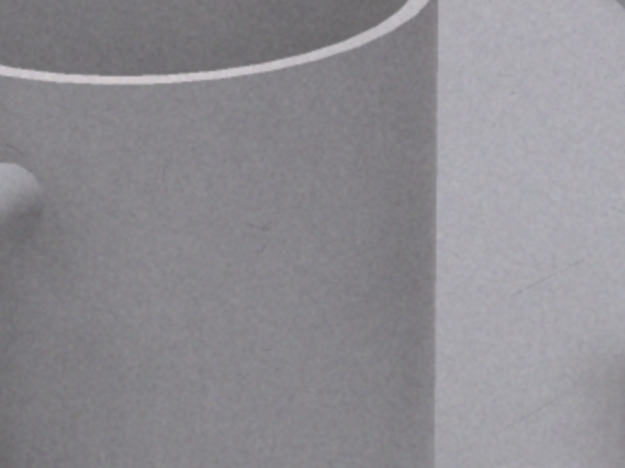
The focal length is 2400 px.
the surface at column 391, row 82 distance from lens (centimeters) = 36.2
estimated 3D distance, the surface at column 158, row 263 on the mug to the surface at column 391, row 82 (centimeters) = 4.5
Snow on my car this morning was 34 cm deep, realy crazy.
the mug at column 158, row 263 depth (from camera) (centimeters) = 35.4
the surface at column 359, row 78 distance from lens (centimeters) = 35.5
